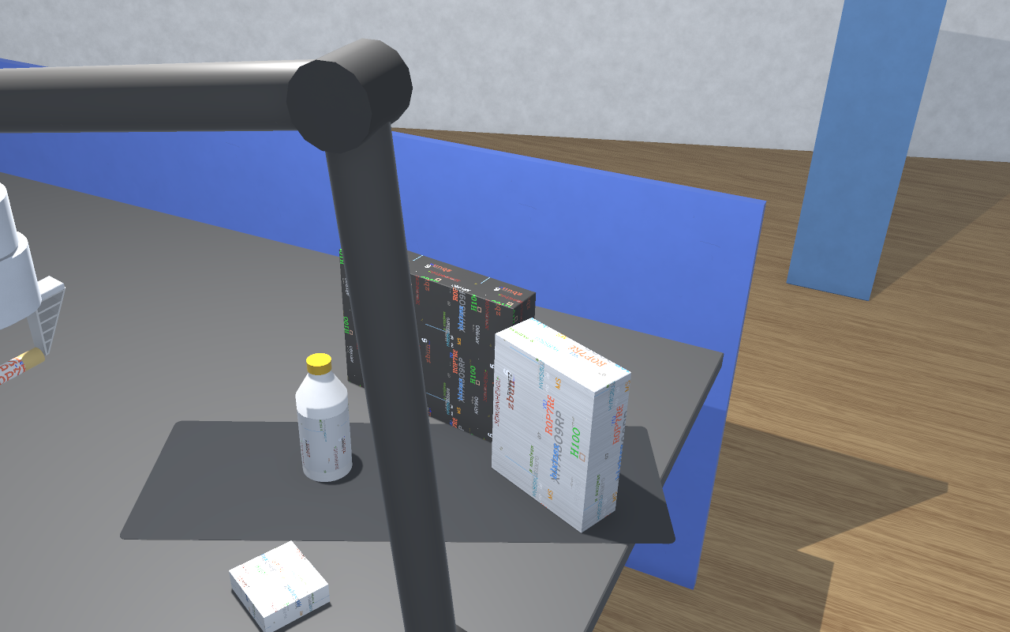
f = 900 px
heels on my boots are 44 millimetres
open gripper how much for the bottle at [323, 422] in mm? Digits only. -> 62
